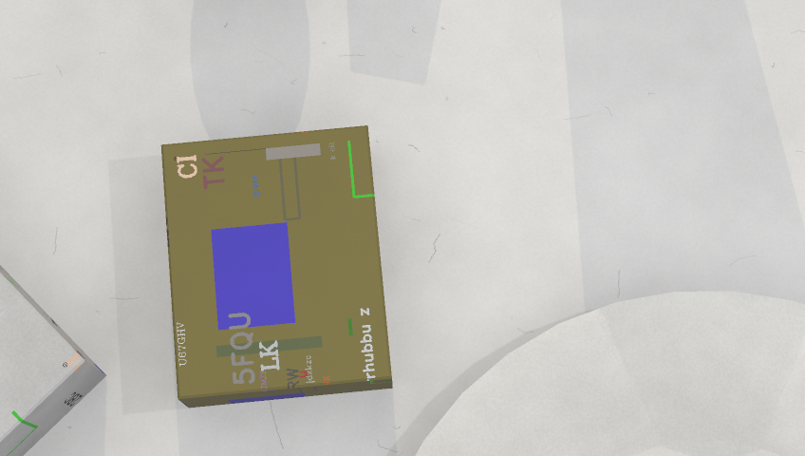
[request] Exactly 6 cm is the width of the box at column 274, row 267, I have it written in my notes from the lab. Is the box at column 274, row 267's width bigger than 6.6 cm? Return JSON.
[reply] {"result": false}
